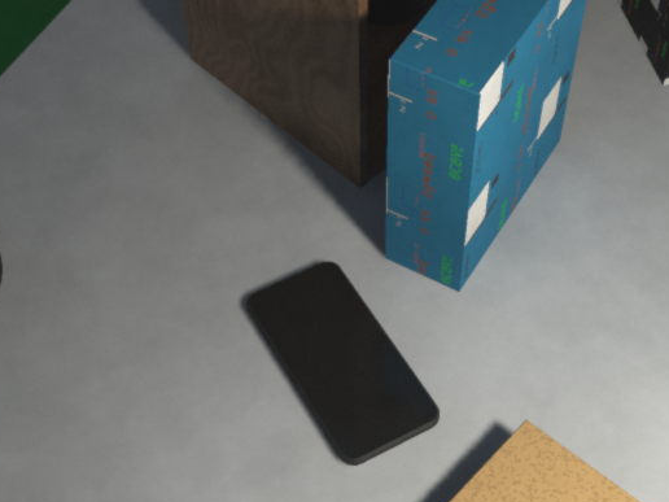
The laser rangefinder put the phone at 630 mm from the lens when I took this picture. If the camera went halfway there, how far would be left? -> 315 mm.
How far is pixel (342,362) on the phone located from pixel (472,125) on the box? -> 148 mm.
